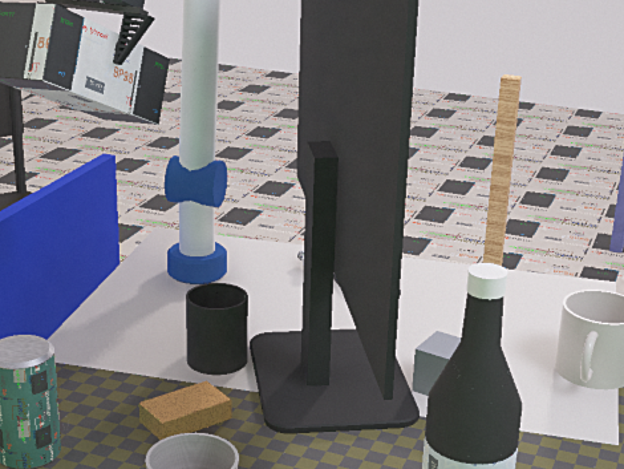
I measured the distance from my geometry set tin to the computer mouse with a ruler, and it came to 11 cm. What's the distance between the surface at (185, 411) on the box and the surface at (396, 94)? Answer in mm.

459 mm.

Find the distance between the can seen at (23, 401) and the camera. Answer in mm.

1111 mm.

